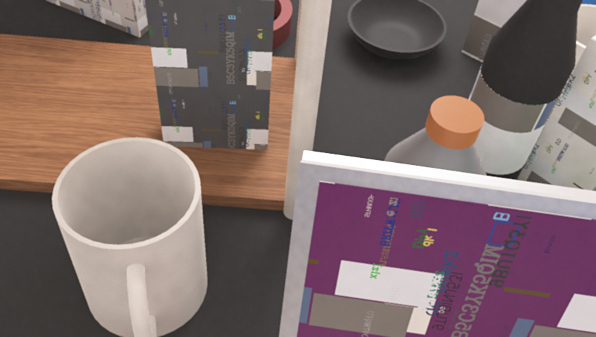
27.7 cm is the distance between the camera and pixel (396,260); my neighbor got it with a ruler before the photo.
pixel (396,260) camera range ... 27.7 cm
